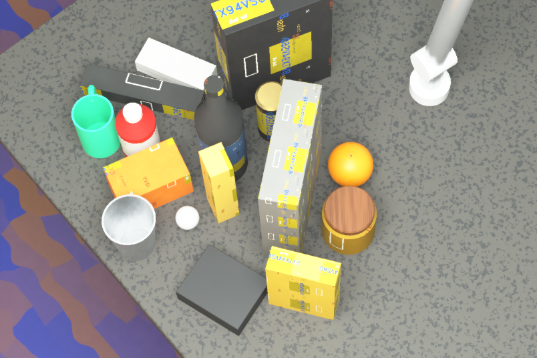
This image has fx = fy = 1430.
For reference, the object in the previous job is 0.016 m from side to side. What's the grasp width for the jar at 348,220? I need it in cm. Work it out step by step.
Depth: about 226.5 cm
Edges: (322, 220), (375, 220)
Span in the image = 375 - 322 = 53 px
Actual span = depth * span in the image / focal length = 226.5 * 53 / 1430 = 8.4 cm
